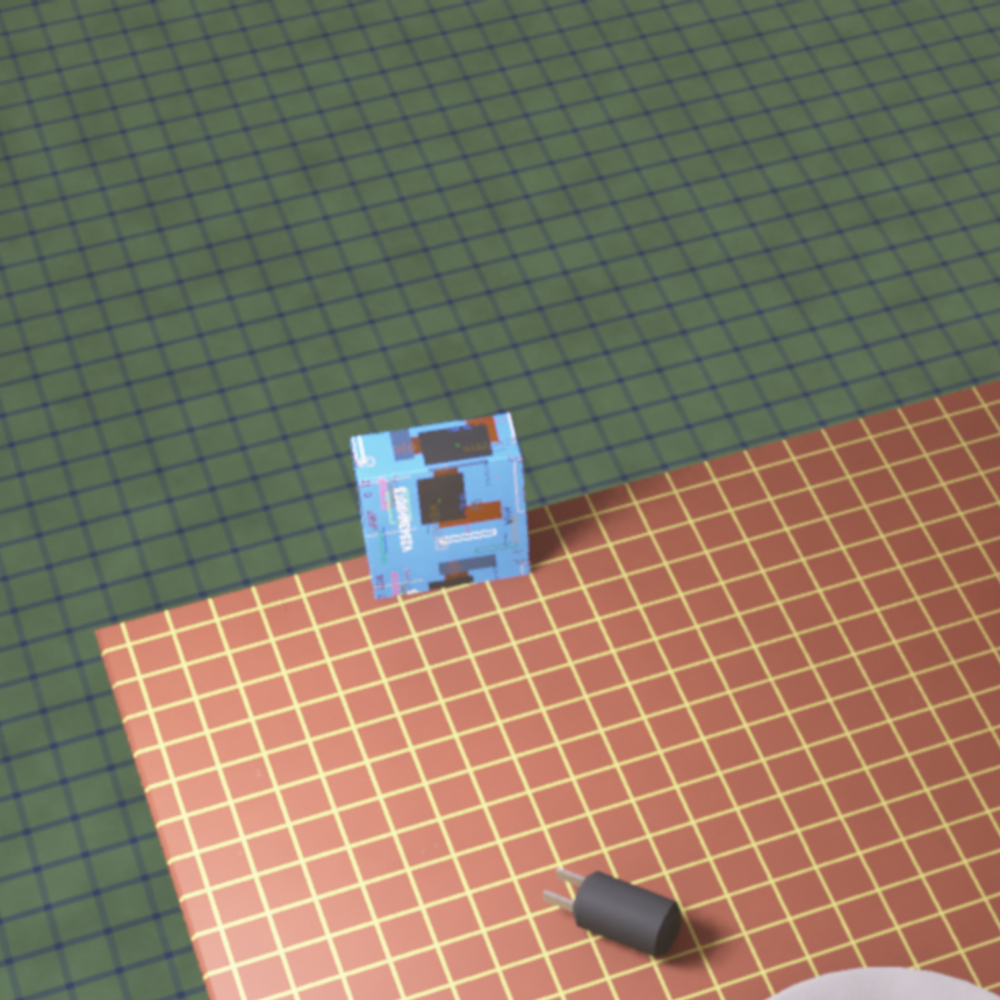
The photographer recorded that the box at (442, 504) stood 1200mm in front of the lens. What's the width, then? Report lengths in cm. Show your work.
Depth = 120.0 cm (given)
Edge pixels: (363, 518), (523, 493)
Apparent size = √((523 - 363)² + (518 - 493)²) = 162 px
Focal length ≈ 2660 px
True size = depth · apparent size / focal length = 120.0 · 162 / 2660 = 7.3 cm
